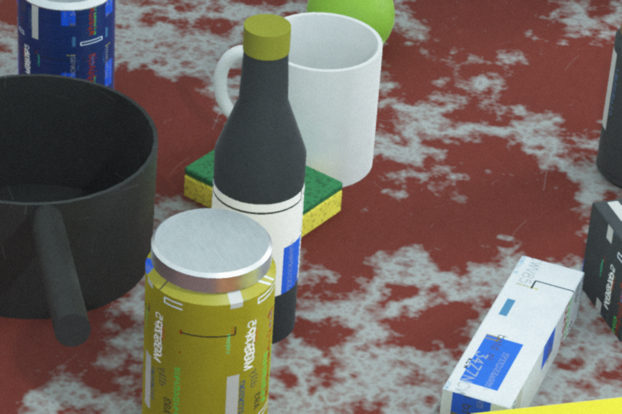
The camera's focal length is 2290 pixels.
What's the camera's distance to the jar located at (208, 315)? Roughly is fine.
1.4 m.
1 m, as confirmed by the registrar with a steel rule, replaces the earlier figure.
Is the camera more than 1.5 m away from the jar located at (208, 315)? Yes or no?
No.
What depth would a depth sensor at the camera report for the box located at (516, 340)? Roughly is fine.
1.1 m.
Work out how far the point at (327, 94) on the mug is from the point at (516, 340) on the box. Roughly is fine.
0.2 m.
